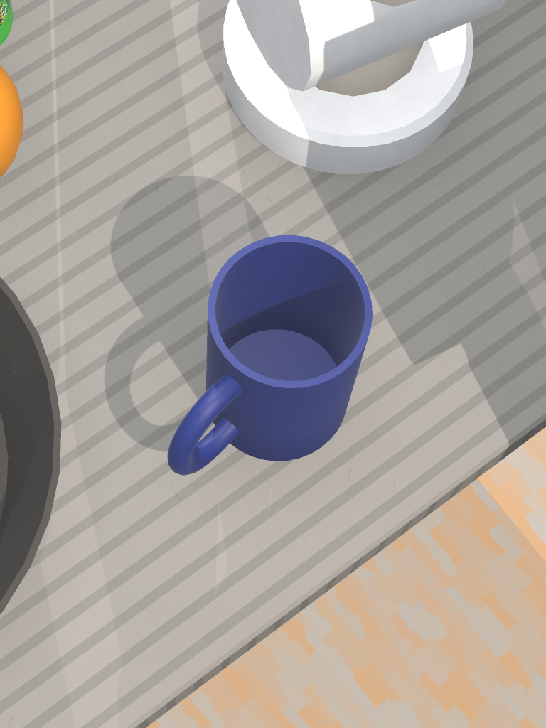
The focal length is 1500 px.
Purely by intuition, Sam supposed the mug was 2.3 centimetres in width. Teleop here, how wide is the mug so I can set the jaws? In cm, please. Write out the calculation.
Depth ≈ 61.0 cm
Endpoints: (207, 346), (353, 385)
Size in the image = √((353 - 207)² + (385 - 346)²) = 151 px
Actual size = depth × size in the image / focal length = 61.0 × 151 / 1500 = 6.1 cm
